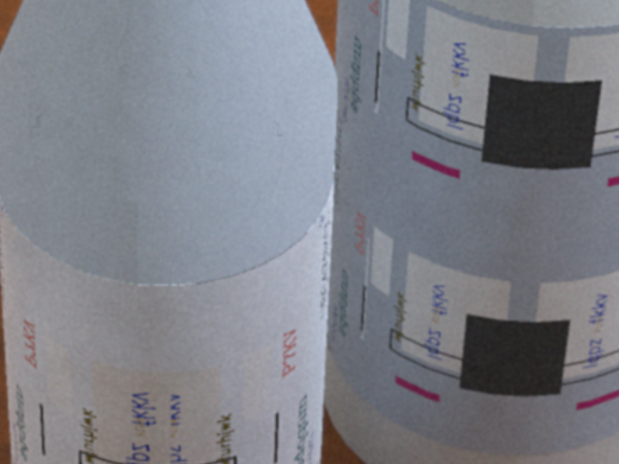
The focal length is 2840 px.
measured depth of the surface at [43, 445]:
42.8 centimetres.
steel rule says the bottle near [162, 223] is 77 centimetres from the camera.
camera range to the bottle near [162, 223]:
77 centimetres.
